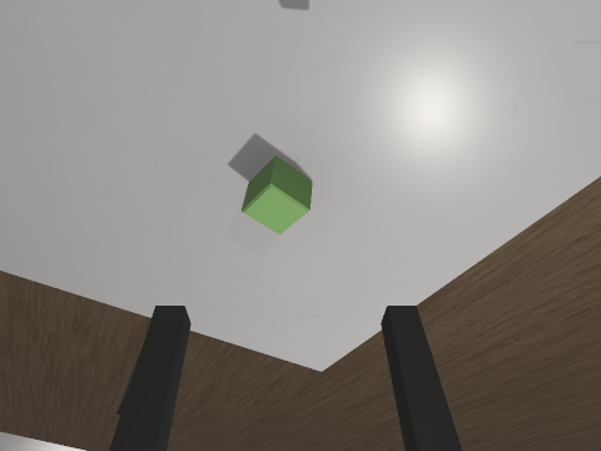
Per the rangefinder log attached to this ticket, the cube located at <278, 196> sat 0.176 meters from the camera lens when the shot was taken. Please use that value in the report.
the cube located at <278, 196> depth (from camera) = 0.176 meters.
